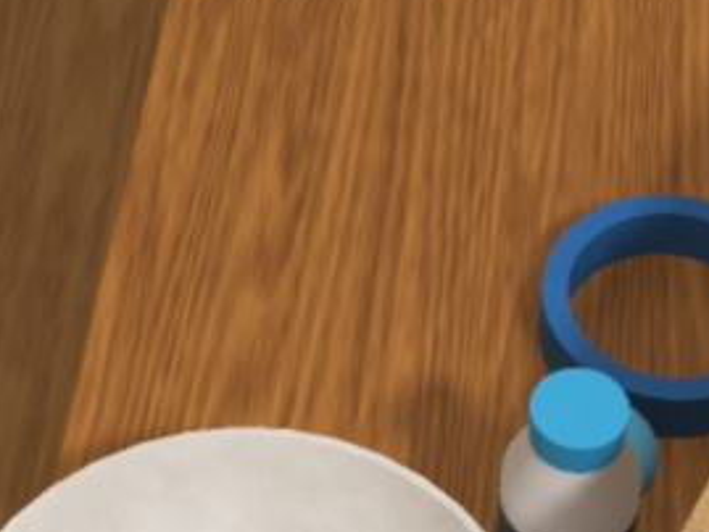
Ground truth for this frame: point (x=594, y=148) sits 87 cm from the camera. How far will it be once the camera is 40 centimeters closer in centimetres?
Going by the figure you gave, it's 47 centimeters.
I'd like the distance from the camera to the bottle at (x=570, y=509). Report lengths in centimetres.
The camera is 67.4 centimeters from the bottle at (x=570, y=509).
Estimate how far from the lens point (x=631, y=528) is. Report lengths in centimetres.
69.4 centimeters from the camera.
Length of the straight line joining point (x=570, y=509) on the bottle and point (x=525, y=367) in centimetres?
Straight line: 13.8 centimeters.
